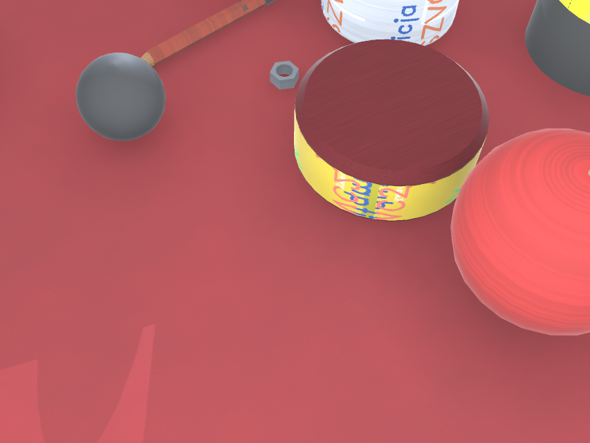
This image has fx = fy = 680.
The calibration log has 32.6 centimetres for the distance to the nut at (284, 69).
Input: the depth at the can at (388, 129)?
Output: approximately 26.7 centimetres
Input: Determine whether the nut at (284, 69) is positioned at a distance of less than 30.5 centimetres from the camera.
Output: no
